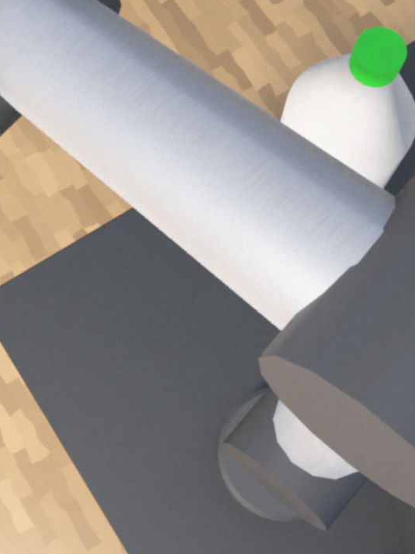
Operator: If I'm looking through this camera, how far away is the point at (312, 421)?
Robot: about 31.1 centimetres
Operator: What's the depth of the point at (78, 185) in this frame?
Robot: about 146.2 centimetres
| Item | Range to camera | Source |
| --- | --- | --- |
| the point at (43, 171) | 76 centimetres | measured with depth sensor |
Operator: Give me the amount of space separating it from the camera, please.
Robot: 76 centimetres
